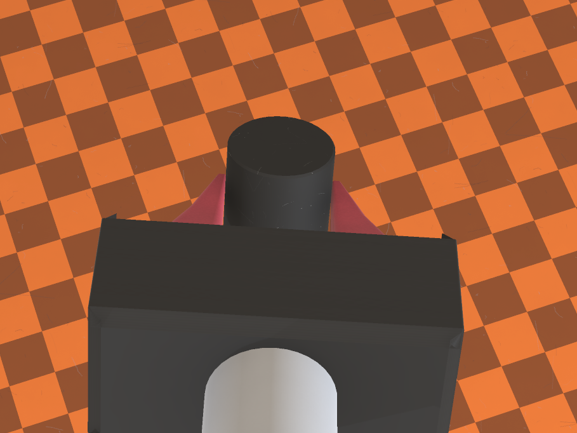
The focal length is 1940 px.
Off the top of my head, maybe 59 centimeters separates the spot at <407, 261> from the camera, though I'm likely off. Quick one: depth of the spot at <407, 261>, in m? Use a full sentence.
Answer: The spot at <407, 261> has a depth from the camera of 0.679 m.
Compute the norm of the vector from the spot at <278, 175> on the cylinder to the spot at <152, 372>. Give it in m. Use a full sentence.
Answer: From the spot at <278, 175> on the cylinder to the spot at <152, 372> it is 0.108 m.
